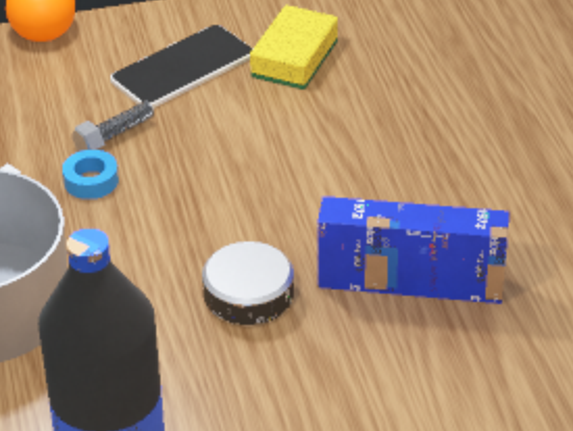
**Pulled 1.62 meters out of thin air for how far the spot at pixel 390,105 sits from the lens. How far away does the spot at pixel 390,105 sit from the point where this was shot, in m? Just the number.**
1.91

